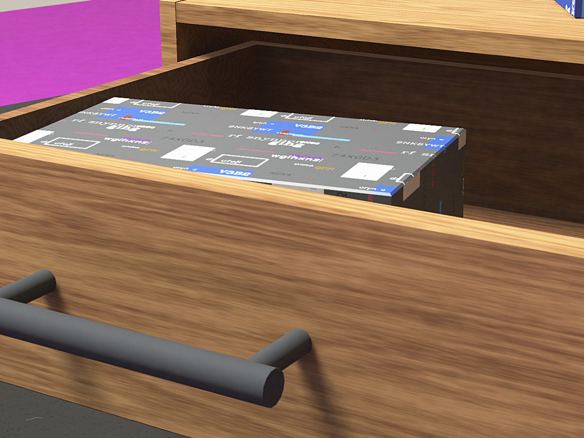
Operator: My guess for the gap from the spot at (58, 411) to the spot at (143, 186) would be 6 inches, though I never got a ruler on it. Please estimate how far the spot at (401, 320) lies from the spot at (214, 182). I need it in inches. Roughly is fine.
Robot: 3 inches
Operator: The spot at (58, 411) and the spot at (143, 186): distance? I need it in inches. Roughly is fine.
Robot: 12 inches
